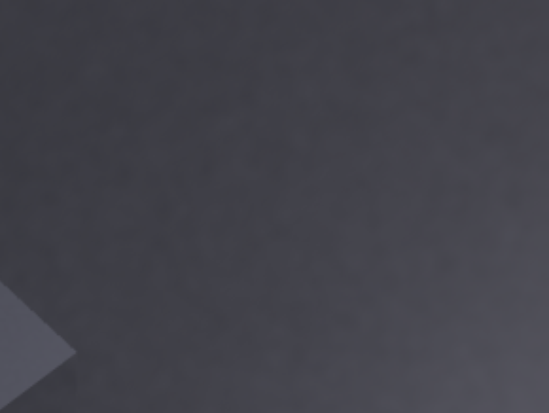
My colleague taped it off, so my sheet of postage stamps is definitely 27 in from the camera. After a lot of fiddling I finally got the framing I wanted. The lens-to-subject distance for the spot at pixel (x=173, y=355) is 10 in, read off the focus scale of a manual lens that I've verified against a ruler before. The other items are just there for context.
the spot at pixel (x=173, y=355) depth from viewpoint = 10 in.
